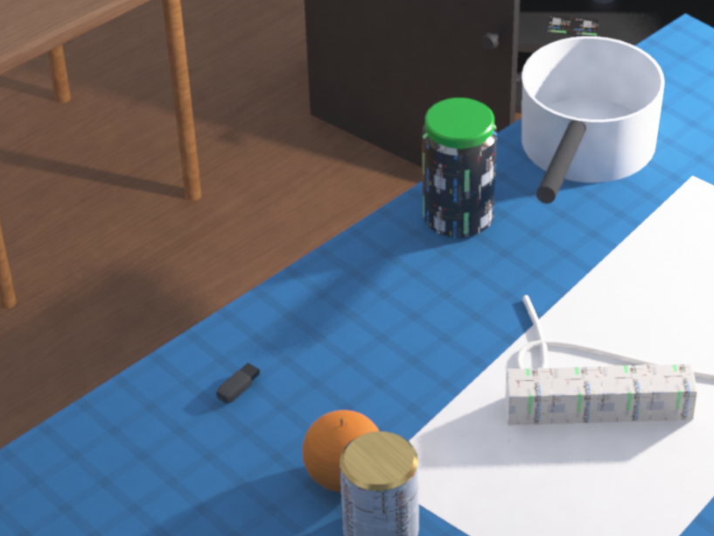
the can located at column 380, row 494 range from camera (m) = 1.69
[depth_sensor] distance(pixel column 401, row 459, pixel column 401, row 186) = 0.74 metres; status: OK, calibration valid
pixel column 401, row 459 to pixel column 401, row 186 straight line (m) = 0.74
